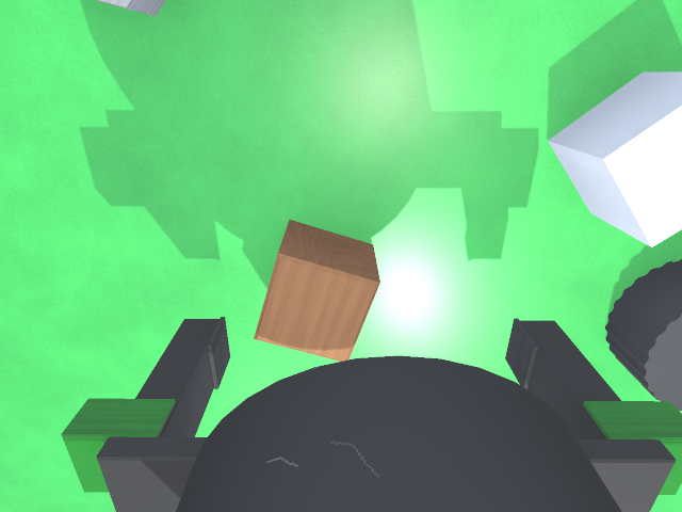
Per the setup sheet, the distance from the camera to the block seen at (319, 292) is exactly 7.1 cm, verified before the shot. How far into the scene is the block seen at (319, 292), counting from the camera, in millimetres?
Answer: 71 mm.
